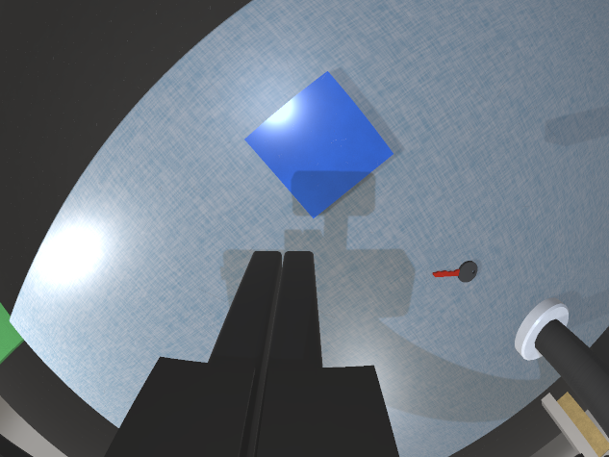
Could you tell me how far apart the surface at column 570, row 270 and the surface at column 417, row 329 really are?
0.234 meters
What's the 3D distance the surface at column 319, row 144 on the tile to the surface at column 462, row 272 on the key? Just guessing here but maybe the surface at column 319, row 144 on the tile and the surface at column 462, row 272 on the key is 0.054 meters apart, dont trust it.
0.181 meters
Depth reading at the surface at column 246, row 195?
0.228 meters
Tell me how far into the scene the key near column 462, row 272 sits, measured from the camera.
0.251 meters
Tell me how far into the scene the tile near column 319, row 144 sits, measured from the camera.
0.212 meters
